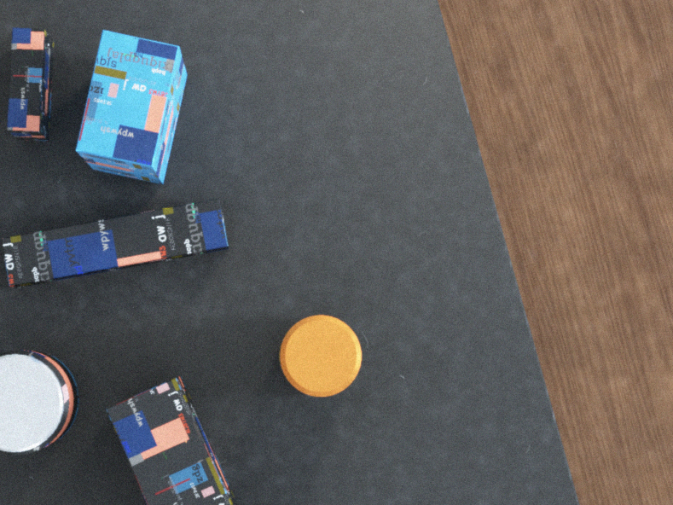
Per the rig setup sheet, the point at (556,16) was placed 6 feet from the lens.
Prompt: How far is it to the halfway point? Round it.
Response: 3 feet

